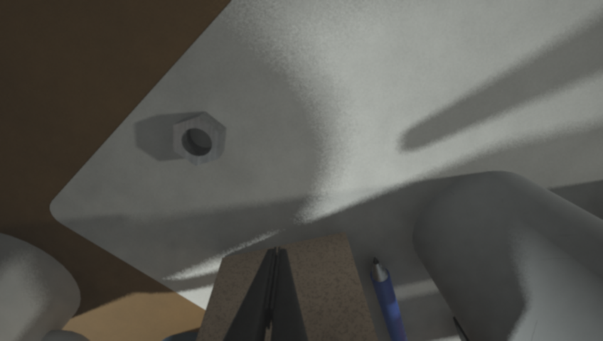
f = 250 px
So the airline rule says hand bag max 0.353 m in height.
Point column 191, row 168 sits 0.121 m from the camera.
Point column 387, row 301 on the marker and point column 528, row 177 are 0.104 m apart.
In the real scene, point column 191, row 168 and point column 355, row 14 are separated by 0.097 m, point to point.
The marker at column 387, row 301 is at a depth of 0.154 m.
